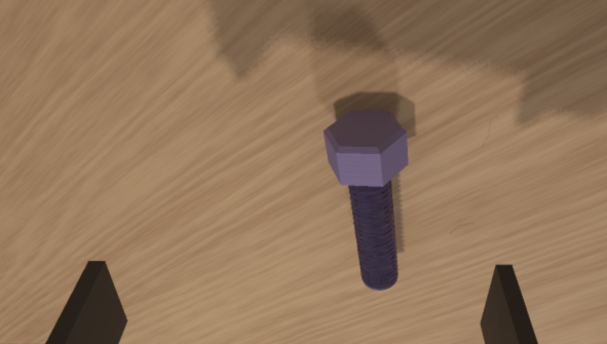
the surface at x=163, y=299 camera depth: 299 mm
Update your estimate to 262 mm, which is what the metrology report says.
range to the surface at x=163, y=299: 262 mm
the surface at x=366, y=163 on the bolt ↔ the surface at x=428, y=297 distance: 89 mm
